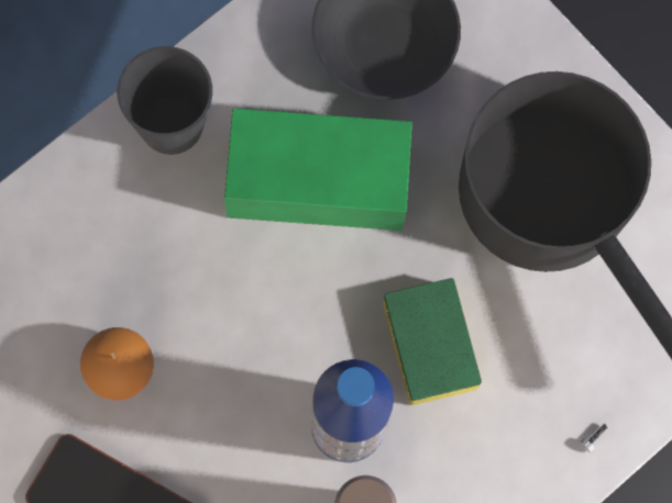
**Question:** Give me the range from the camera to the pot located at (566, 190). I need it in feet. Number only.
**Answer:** 5.7

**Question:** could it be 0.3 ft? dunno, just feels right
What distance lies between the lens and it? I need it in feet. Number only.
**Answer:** 5.7

